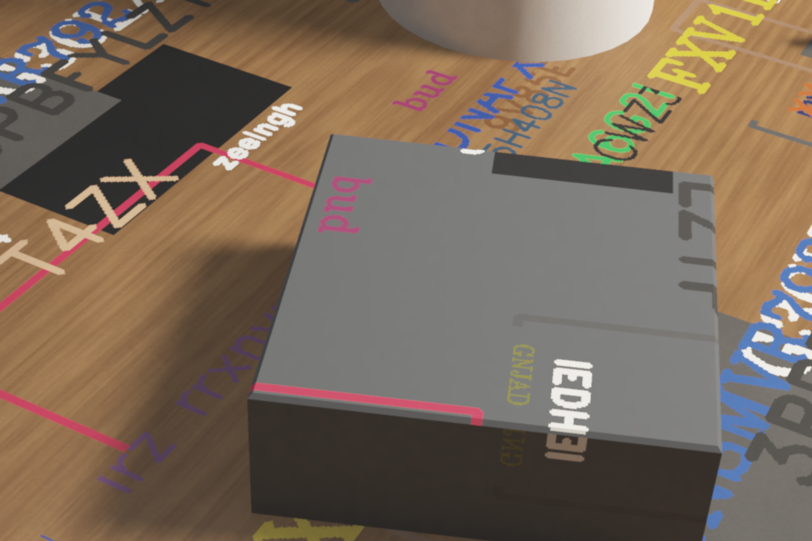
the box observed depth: 27 cm
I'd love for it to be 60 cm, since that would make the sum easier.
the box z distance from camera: 27 cm
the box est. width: 8 cm
